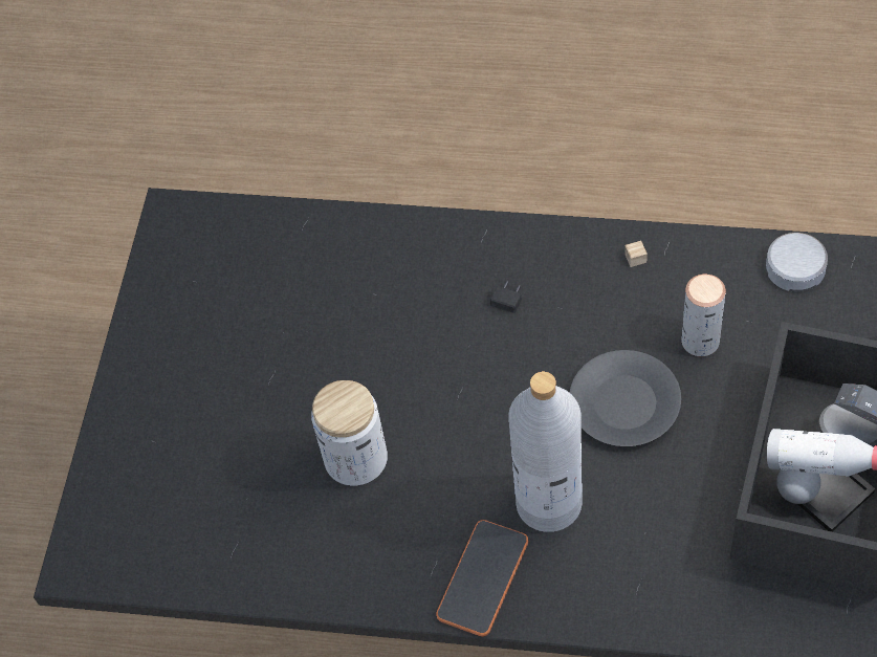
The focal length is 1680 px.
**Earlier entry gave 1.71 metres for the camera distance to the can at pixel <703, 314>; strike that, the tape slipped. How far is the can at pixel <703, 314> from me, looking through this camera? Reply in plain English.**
Seen from the camera, the can at pixel <703, 314> lies at a depth of 2.25 metres.

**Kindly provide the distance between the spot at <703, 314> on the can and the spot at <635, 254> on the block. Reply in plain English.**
The spot at <703, 314> on the can and the spot at <635, 254> on the block are 0.2 metres apart.

